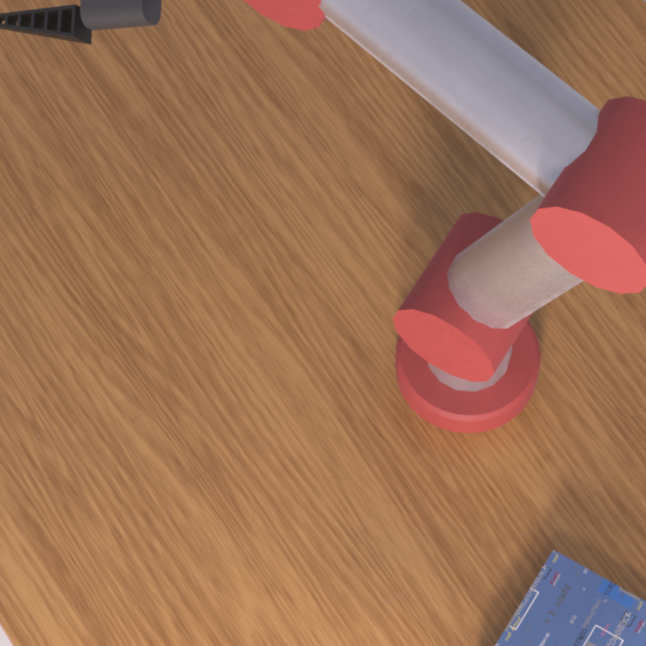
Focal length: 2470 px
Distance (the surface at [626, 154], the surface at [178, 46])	2.4 ft
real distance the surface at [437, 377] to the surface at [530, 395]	0.3 ft
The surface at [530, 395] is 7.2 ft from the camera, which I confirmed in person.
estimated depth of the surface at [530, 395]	7.2 ft
